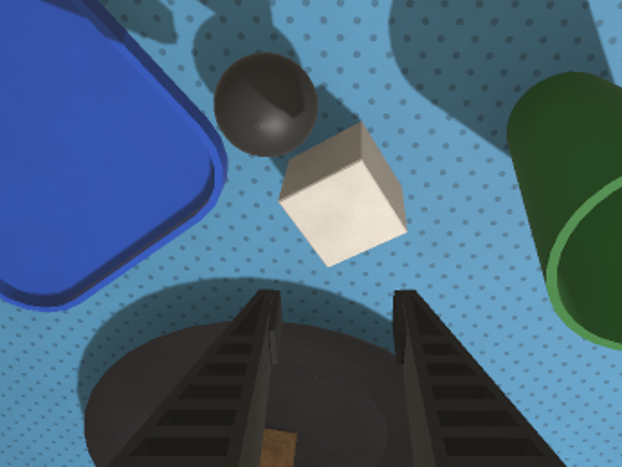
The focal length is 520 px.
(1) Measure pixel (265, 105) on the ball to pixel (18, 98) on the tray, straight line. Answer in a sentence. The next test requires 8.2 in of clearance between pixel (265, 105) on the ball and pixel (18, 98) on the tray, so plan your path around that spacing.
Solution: My estimate is 5 in.
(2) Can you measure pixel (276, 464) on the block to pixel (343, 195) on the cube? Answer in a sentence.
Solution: That's roughly 8.3 in.
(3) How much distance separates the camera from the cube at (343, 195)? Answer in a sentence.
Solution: It's roughly 8.4 in from the lens.
